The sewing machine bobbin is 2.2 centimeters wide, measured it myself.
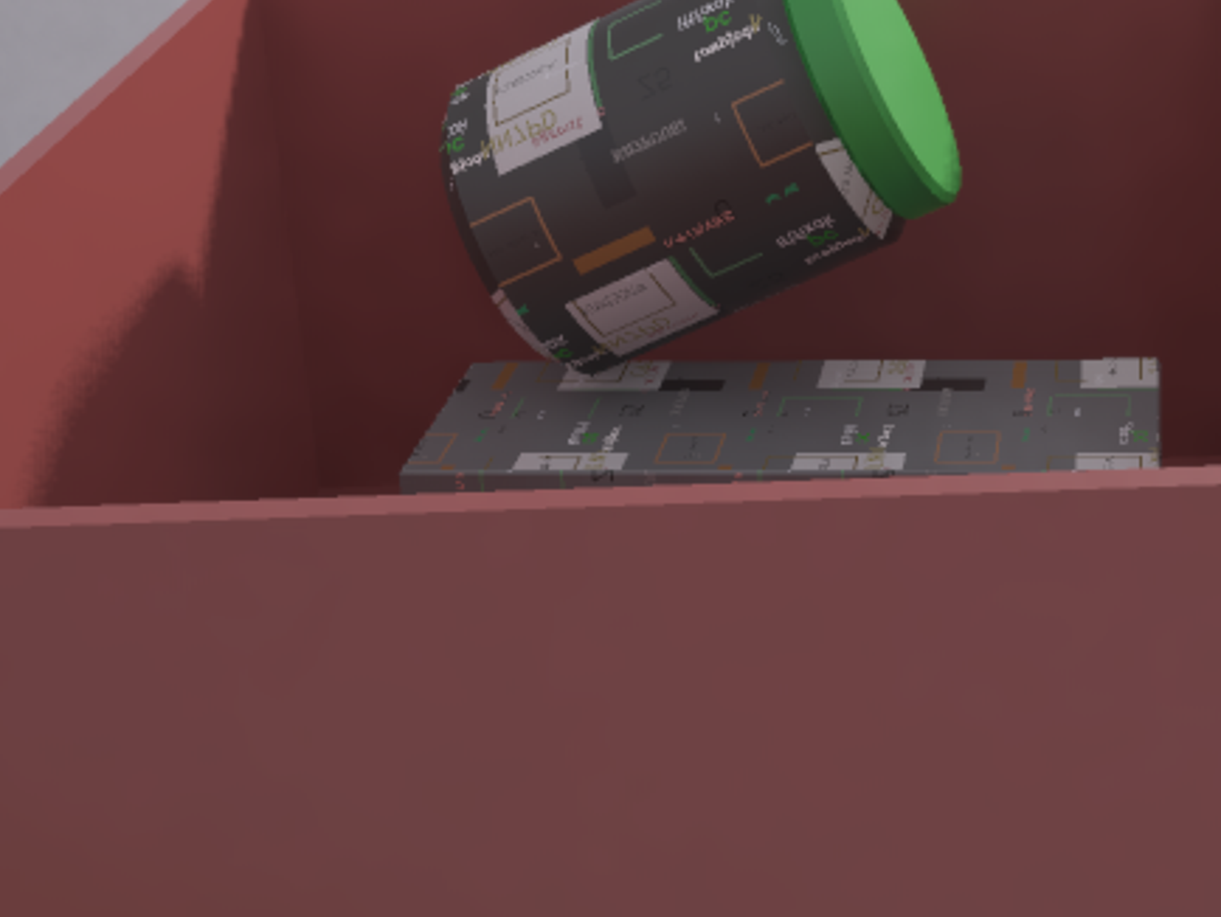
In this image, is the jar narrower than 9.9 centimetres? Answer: Yes.
